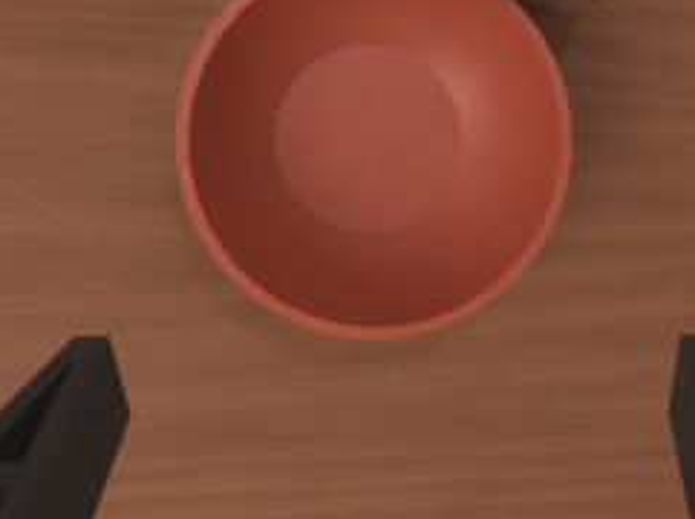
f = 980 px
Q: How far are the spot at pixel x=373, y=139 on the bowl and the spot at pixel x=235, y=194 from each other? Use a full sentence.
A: The segment joining the spot at pixel x=373, y=139 on the bowl and the spot at pixel x=235, y=194 has a length of 4.2 cm.
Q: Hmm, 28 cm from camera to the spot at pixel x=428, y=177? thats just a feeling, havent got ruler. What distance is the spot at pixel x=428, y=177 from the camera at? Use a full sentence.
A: The spot at pixel x=428, y=177 has a depth from the camera of 27.7 cm.
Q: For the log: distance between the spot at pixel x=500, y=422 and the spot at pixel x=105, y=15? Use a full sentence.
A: The spot at pixel x=500, y=422 and the spot at pixel x=105, y=15 are 16 cm apart.
